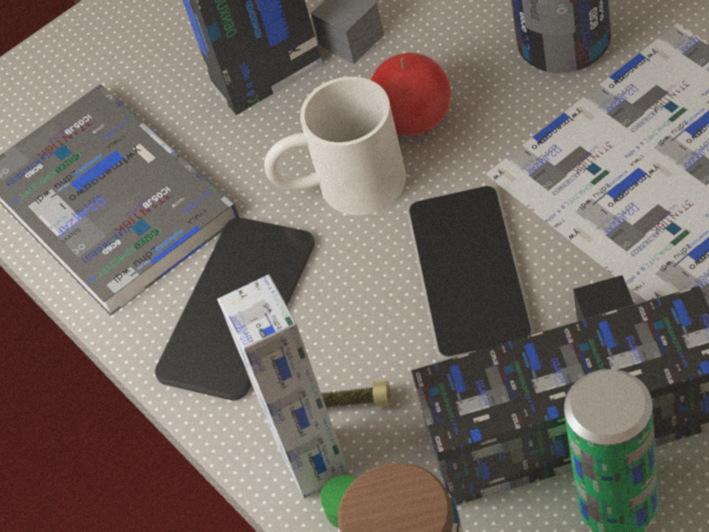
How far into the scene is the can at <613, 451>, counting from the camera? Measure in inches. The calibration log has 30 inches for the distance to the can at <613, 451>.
30 inches
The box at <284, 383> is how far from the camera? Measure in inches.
31.4 inches
